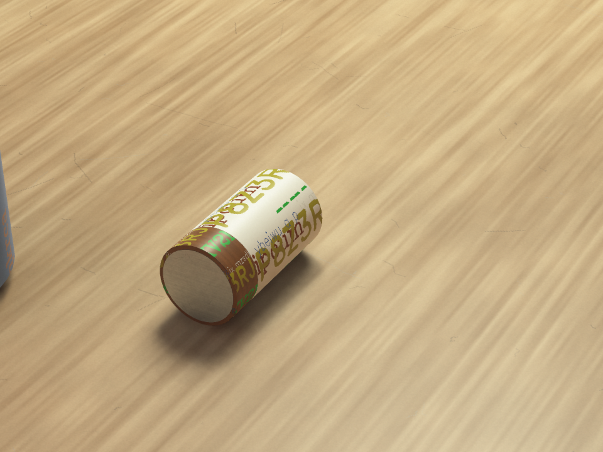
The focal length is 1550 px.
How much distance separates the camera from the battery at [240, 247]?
54.7 centimeters

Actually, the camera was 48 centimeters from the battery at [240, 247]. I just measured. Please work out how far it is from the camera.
48 centimeters

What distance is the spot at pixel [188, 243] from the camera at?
47.7 centimeters

